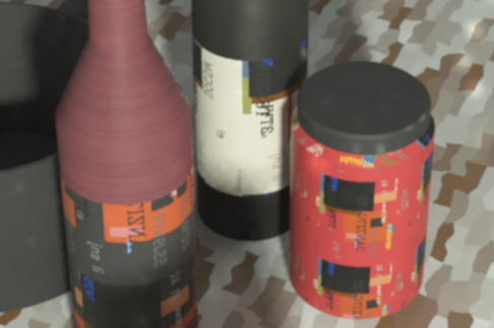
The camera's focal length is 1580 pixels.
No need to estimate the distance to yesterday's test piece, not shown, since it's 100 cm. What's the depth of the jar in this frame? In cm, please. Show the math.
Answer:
Physical span ≈ 8.7 cm
Opposite edges: (290, 188), (429, 192)
Span in pixels = √((429 − 290)² + (192 − 188)²) = 139 px
Distance from the camera = focal length × physical span / span in pixels = 1580 × 8.7 / 139 = 98.9 cm
